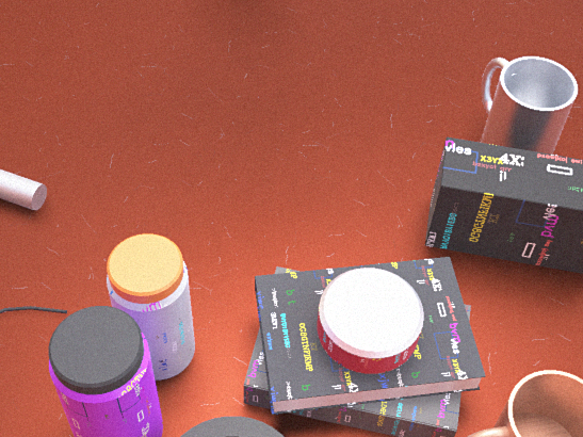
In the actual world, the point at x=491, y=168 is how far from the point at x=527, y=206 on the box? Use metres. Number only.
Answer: 0.047
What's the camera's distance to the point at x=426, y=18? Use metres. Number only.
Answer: 1.074
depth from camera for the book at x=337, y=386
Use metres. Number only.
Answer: 0.706
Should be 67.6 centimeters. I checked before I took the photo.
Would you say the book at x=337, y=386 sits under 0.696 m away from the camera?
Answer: Yes
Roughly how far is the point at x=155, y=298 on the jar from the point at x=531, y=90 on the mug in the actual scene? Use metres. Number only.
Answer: 0.446
